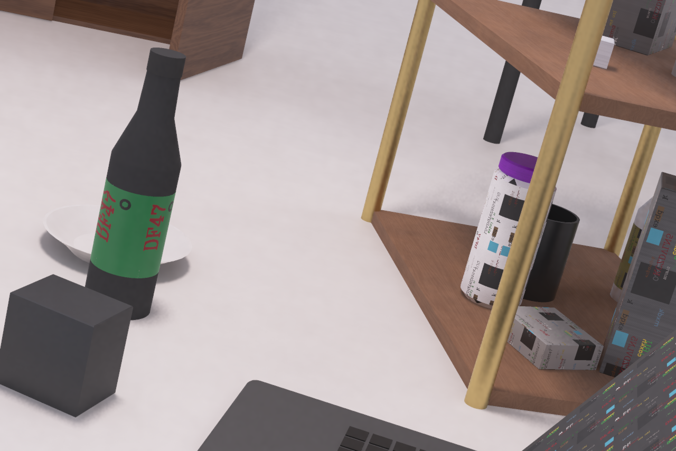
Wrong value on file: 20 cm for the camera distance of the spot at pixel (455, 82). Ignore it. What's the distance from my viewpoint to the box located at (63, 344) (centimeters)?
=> 94.1
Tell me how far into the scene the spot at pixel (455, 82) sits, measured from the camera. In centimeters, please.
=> 250.4
